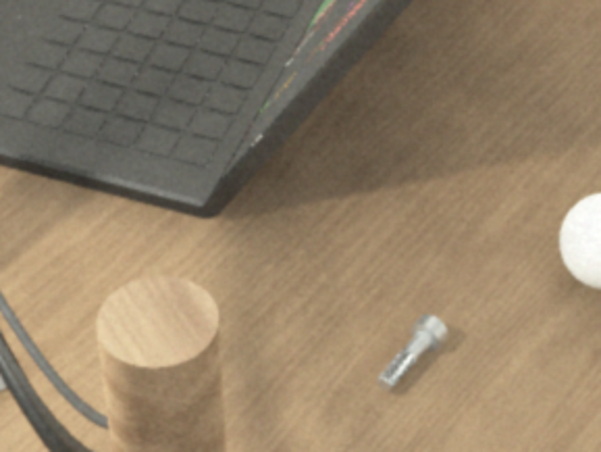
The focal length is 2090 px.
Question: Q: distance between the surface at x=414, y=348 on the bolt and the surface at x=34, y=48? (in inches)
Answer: 10.5 in

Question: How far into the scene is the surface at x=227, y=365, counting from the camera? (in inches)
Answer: 35.7 in

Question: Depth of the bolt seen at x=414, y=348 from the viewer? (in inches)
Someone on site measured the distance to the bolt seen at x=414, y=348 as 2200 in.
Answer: It looks closer to 35.3 in, so I'd double-check that 2200 in.

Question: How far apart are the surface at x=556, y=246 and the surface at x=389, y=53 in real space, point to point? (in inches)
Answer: 6 in

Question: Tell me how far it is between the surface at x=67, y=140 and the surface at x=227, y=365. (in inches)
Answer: 6 in

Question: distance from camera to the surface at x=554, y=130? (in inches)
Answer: 39.6 in

